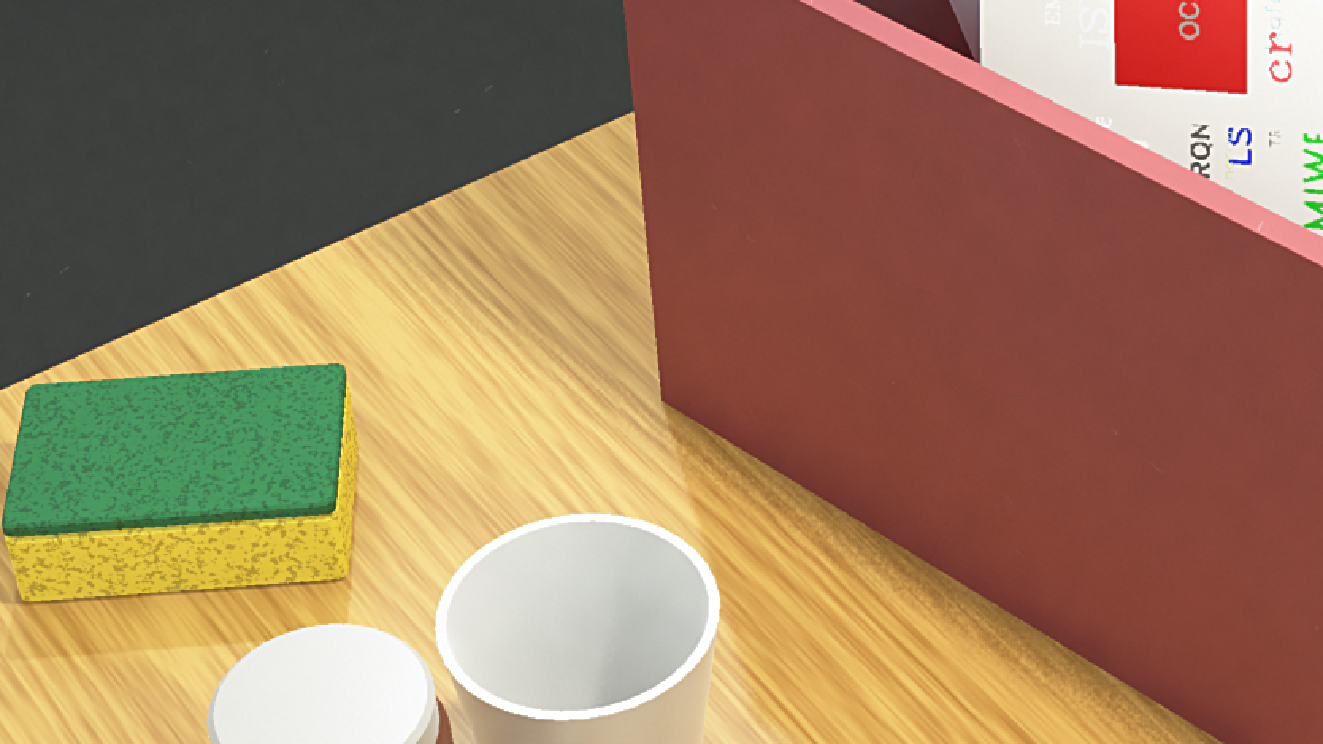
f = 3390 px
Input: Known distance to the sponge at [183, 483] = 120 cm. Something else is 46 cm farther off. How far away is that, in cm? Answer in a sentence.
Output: It works out to 166 cm.
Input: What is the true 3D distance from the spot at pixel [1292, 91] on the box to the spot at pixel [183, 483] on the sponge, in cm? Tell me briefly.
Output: 42.1 cm
